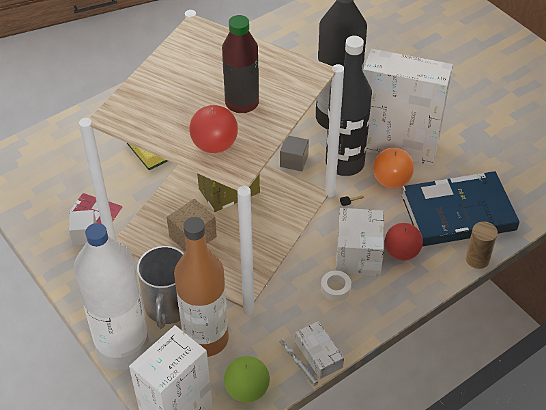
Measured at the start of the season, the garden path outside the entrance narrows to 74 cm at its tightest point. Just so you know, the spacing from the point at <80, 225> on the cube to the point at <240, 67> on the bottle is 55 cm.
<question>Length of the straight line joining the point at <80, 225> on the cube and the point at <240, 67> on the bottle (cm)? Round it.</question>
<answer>The Euclidean distance from the point at <80, 225> on the cube to the point at <240, 67> on the bottle measures 55 cm.</answer>
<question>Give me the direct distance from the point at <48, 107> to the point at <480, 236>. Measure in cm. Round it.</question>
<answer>The segment joining the point at <48, 107> and the point at <480, 236> has a length of 224 cm.</answer>
